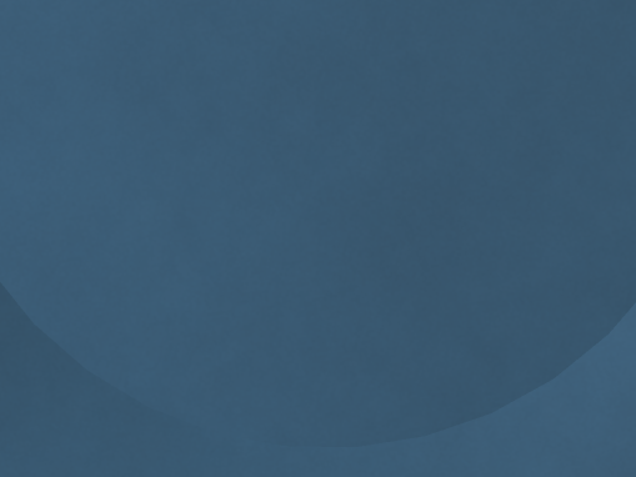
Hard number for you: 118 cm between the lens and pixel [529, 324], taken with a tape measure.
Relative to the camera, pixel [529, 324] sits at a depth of 118 cm.
